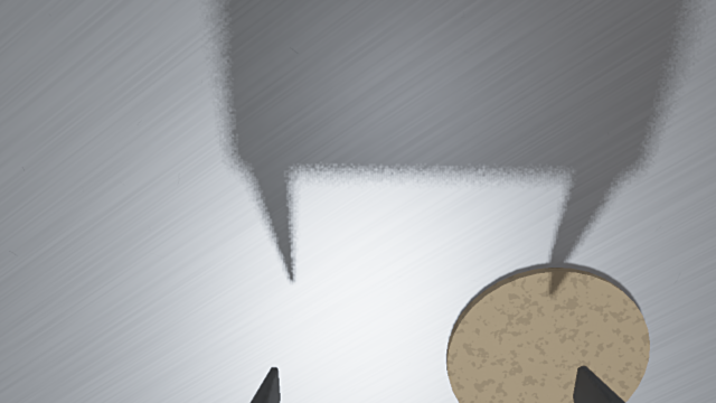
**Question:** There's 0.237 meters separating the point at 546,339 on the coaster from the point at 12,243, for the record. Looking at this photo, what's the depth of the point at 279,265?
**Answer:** approx. 0.196 meters

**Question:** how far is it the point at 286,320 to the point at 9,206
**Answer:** approx. 0.127 meters

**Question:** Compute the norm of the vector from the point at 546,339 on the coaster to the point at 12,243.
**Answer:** 0.237 meters

